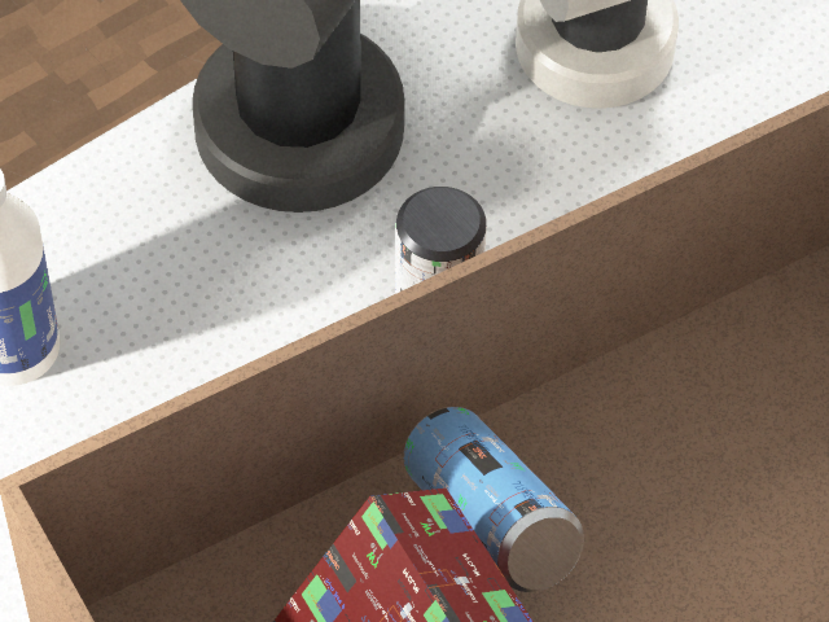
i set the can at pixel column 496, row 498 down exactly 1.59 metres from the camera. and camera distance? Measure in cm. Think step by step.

Distance = 159.0 cm (given)
Answer: 159.0 cm
